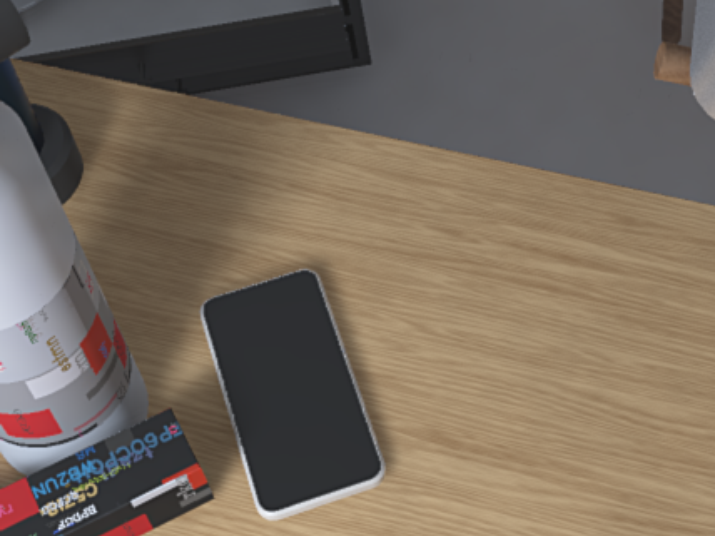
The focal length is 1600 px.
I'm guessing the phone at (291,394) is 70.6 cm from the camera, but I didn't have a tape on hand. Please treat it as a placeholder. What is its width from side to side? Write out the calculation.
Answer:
Depth ≈ 91.1 cm
Endpoints: (228, 413), (352, 372)
Size in pixels = √((352 − 228)² + (413 − 372)²) = 131 px
True size = depth × size in pixels / focal length = 91.1 × 131 / 1600 = 7.5 cm
